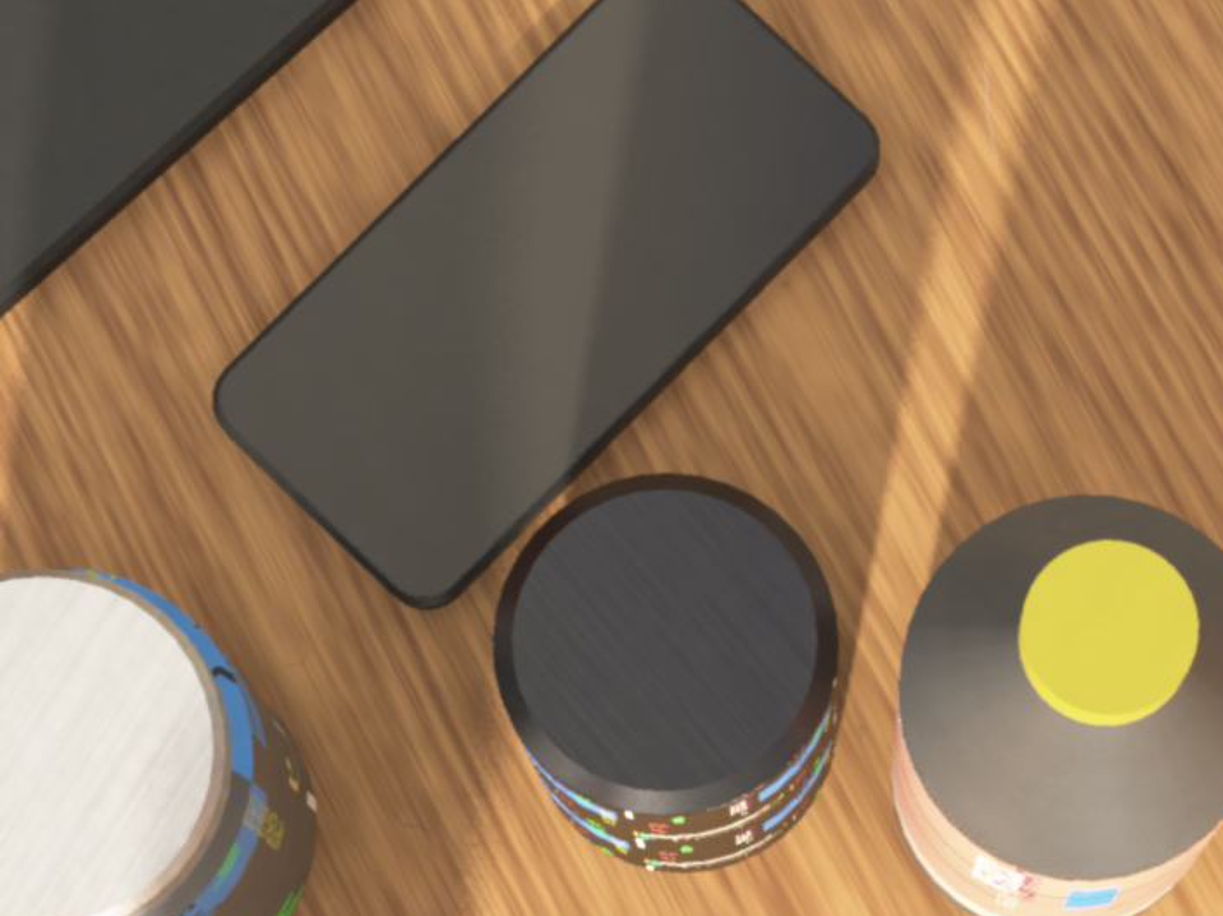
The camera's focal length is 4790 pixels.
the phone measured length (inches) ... 6
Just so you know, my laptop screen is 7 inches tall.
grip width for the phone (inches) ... 3
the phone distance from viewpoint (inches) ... 41
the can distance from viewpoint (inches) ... 36
